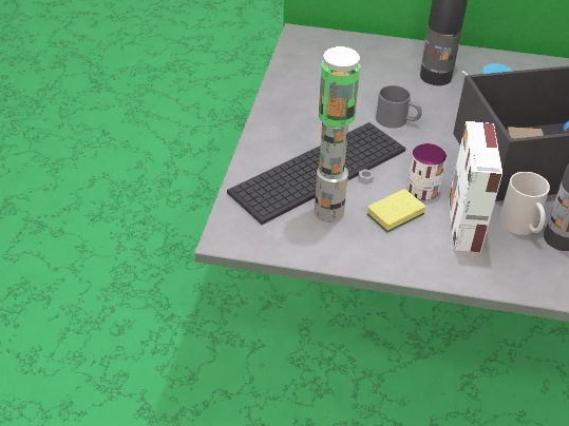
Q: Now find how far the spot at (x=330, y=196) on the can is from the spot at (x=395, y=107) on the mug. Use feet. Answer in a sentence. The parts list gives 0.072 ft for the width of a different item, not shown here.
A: The vector from the spot at (x=395, y=107) on the mug to the spot at (x=330, y=196) on the can has a length of 1.3 ft.
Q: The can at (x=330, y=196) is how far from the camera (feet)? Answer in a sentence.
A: Seen from the camera, the can at (x=330, y=196) lies at a depth of 5.5 ft.
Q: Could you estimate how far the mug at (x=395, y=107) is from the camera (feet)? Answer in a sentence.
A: The range from the camera to the mug at (x=395, y=107) is 6.3 ft.
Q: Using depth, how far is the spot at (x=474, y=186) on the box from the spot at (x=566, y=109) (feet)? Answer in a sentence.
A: Measured point to point, the spot at (x=474, y=186) on the box and the spot at (x=566, y=109) are 1.9 ft apart.
